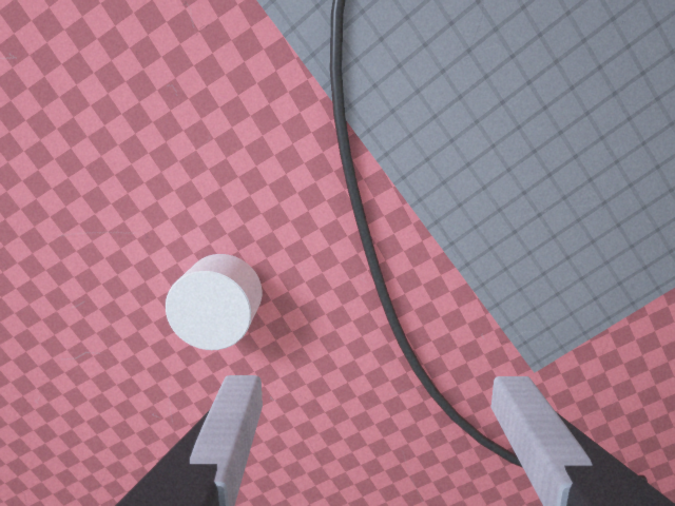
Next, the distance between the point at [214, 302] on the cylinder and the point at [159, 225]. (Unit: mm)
56 mm.
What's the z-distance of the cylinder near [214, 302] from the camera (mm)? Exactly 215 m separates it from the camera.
Roughly 215 mm. The 215 m figure must have the wrong number or unit.
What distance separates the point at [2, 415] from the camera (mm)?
272 mm.
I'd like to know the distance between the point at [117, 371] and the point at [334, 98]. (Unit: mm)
199 mm.
